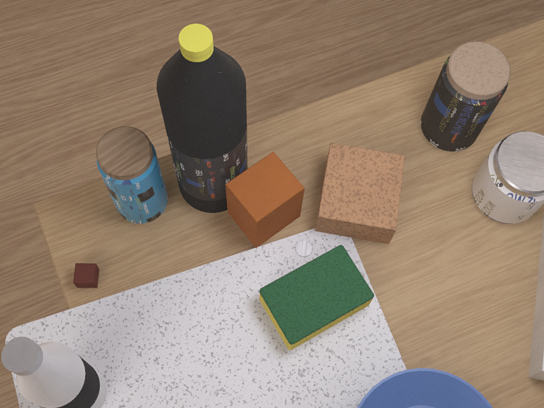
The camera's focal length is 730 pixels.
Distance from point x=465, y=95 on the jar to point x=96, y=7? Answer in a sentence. Taking depth into account, point x=465, y=95 on the jar and point x=96, y=7 are 123.9 centimetres apart.
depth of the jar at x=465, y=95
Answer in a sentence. The range from the camera to the jar at x=465, y=95 is 84.1 centimetres.
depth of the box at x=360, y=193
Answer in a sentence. The camera sees the box at x=360, y=193 at a depth of 88 centimetres.
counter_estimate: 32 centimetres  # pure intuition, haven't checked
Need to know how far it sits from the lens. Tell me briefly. The box at x=360, y=193 sits 88 centimetres from the camera.
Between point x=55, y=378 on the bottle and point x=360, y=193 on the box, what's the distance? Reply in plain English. Straight-line distance, point x=55, y=378 on the bottle to point x=360, y=193 on the box: 40.5 centimetres.
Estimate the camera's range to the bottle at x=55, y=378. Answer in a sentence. The distance from the camera to the bottle at x=55, y=378 is 67.3 centimetres.
